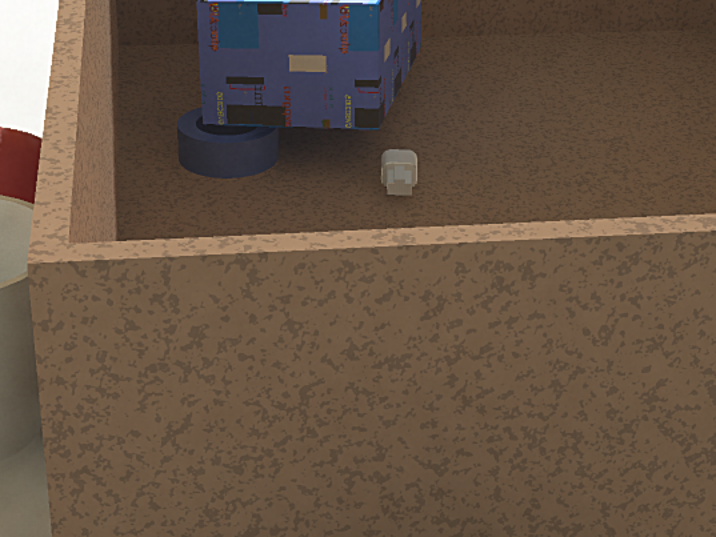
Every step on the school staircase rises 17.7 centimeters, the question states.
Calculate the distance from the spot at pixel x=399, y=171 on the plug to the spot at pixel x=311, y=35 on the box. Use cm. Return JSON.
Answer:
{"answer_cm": 7.7}
